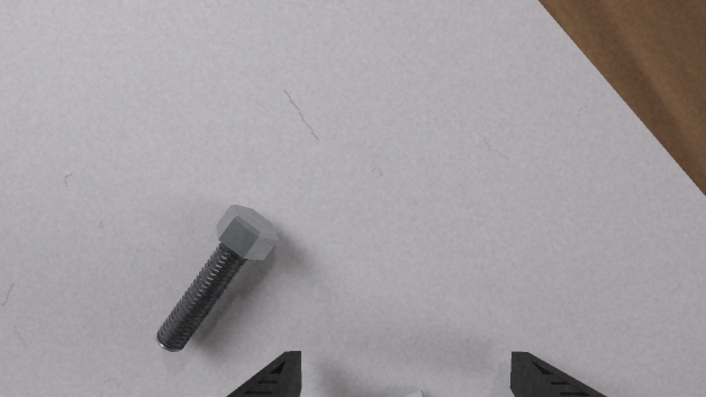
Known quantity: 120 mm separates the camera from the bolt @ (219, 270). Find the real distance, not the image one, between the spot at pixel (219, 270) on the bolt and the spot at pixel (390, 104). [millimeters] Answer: 66
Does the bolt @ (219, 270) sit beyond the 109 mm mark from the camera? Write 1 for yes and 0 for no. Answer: 1
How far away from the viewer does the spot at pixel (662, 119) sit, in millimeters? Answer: 117
